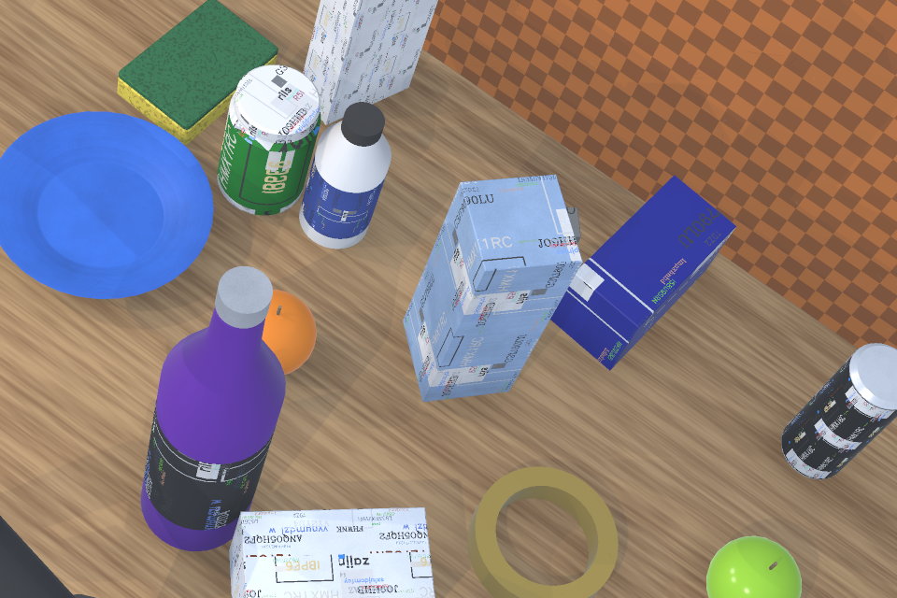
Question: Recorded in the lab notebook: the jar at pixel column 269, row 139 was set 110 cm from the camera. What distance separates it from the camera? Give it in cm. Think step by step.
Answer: Depth = 110.0 cm (as stated)
Answer: 110.0 cm
